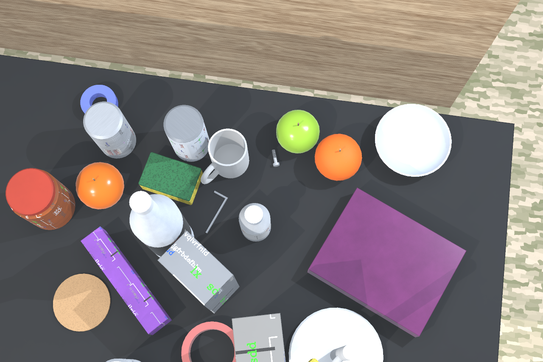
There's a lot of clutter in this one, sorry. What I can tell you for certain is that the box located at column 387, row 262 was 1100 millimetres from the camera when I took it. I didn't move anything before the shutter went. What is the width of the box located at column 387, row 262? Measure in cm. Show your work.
Distance from the camera = 110.0 cm (your figure)
Edges: (331, 230), (442, 294)
Span in pixels = √((442 − 331)² + (294 − 230)²) = 128 px
Focal length ≈ 730 px
True span = distance from the camera × span in pixels / focal length = 110.0 × 128 / 730 = 19.3 cm
